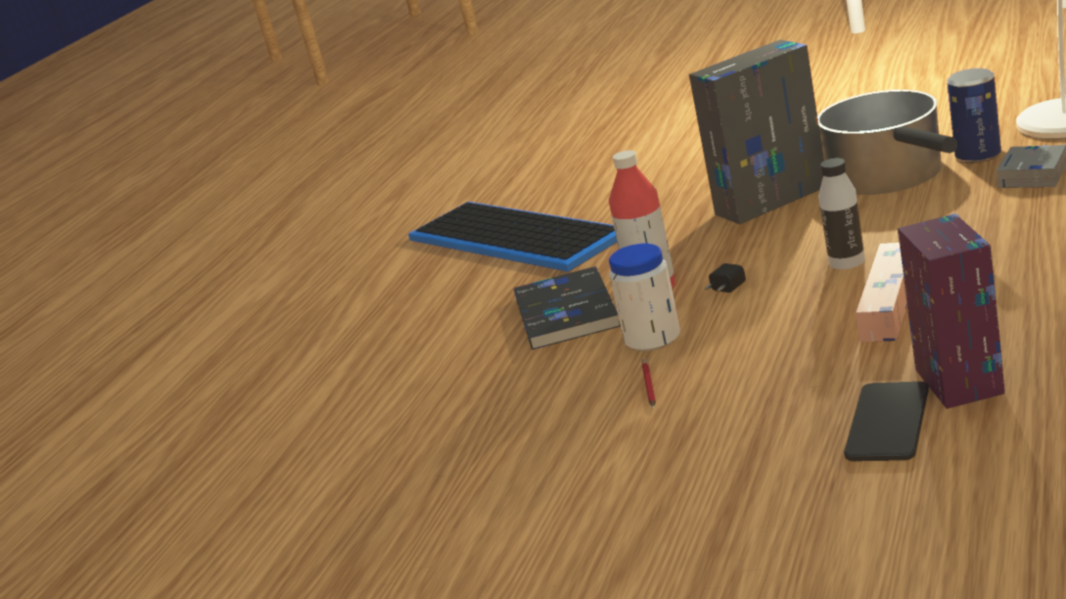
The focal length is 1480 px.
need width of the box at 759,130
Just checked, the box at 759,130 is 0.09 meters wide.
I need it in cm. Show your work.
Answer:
Actual size ≈ 9.0 cm (from the question)
So the width is 9.0 cm.
